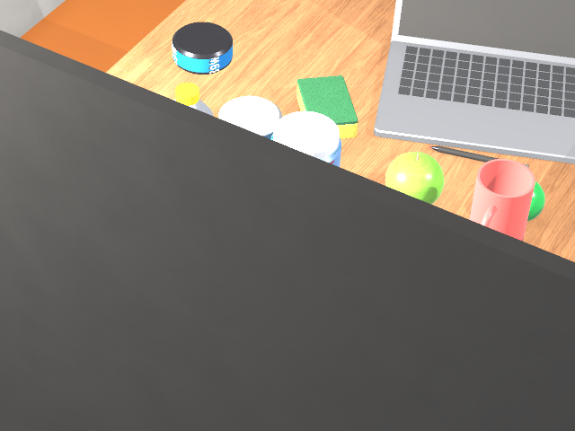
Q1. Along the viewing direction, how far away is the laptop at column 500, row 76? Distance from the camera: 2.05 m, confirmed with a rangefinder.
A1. 2.05 m

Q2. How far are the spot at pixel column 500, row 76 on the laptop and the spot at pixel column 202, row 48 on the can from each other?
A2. About 0.41 m

